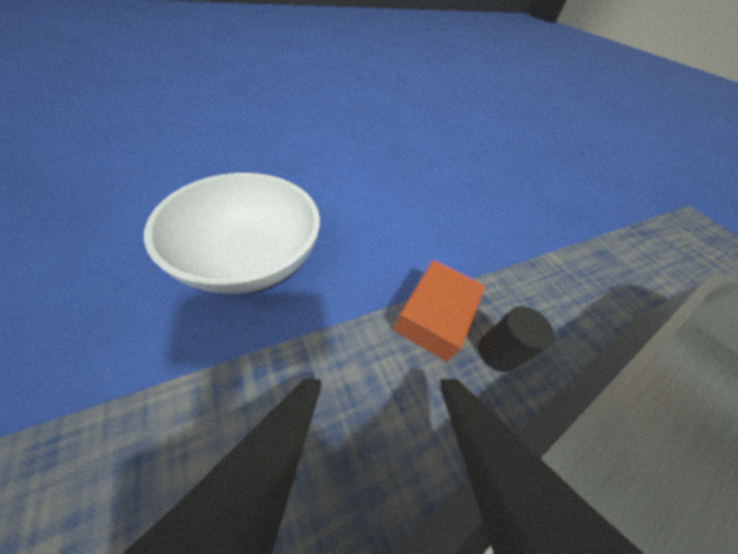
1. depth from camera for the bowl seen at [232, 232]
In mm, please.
Looks like 173 millimetres.
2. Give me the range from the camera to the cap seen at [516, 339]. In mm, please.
I'd estimate 119 millimetres.
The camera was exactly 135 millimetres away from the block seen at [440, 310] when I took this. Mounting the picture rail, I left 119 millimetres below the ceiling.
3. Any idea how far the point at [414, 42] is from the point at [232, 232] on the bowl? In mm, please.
I get 570 millimetres.
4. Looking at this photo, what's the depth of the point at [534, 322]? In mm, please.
124 millimetres from the camera.
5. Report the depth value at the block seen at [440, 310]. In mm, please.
From what you told me, 135 millimetres.
